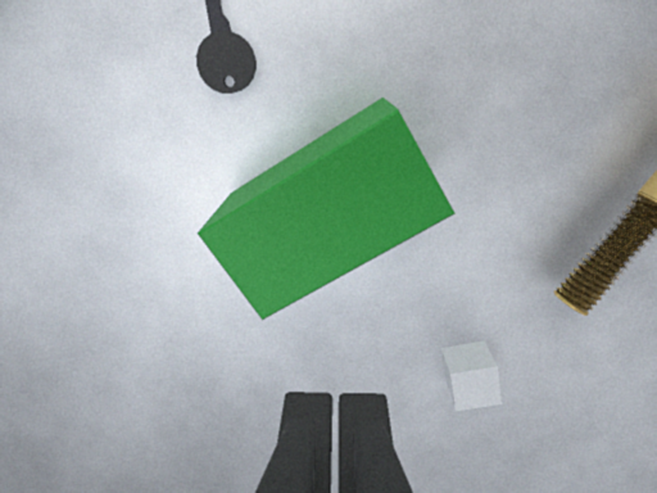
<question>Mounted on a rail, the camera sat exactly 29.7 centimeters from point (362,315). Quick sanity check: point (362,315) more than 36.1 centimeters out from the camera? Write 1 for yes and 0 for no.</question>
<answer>0</answer>
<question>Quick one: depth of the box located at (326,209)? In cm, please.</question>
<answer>19.9</answer>
